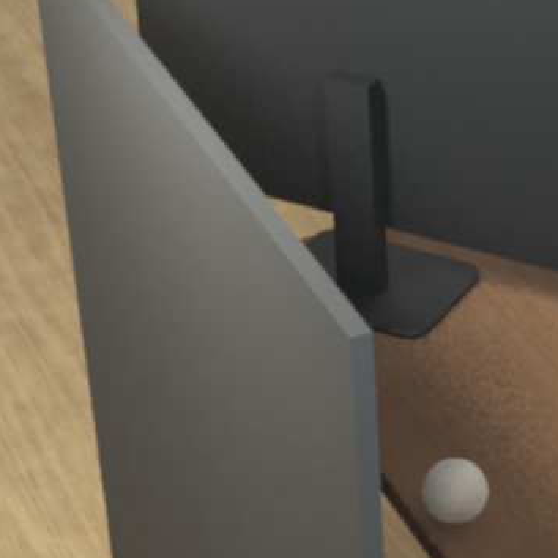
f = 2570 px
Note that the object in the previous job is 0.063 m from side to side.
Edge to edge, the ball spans 0.06 m.
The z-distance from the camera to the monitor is 2.86 m.
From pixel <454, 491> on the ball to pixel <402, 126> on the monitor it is 0.48 m.
